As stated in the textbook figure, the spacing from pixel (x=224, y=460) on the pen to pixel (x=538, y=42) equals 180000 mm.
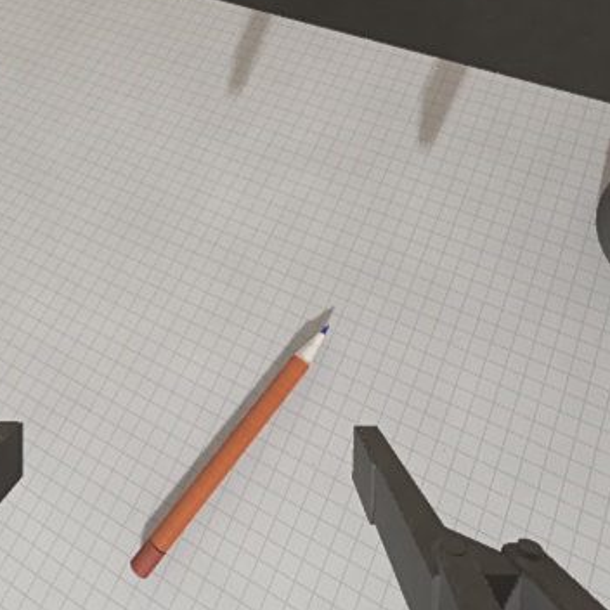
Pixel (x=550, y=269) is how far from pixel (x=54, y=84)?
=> 332 mm
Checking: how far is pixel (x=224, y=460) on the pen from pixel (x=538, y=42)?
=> That 180000 mm doesn't fit this picture. I'd estimate 1409 mm.
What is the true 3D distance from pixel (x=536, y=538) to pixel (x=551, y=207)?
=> 159 mm
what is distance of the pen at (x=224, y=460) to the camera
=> 235 mm
